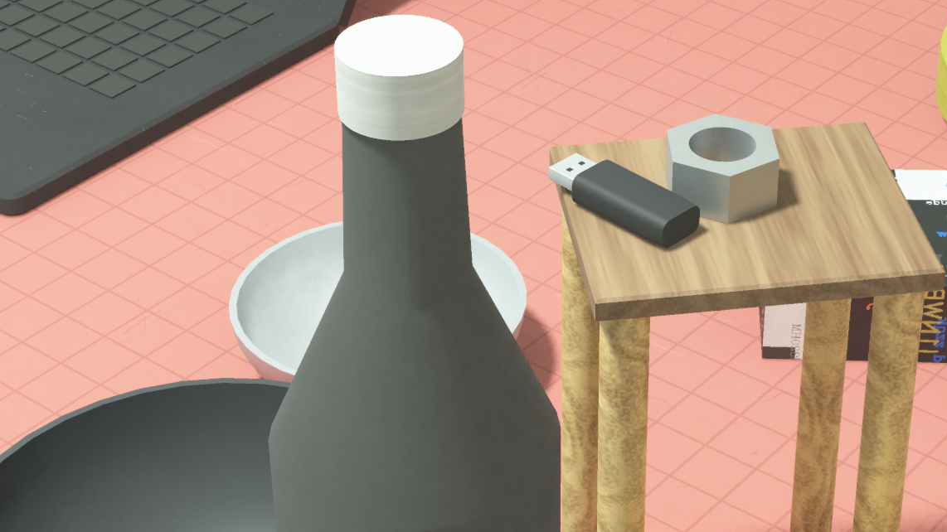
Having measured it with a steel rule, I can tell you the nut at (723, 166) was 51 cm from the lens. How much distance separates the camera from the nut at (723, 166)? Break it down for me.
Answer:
Depth ≈ 51.0 cm, as given
Answer: 51.0 cm
